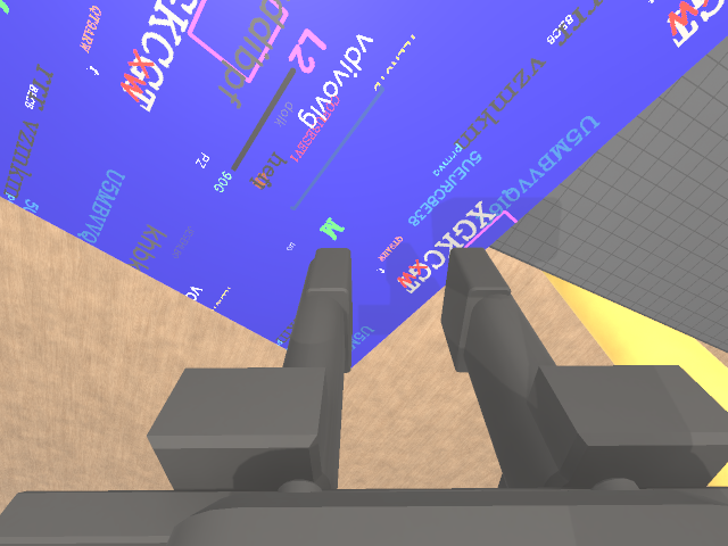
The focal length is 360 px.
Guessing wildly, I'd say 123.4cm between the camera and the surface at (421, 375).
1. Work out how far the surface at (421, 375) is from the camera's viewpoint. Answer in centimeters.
118.1 cm
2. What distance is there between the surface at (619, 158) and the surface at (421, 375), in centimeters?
107.9 cm
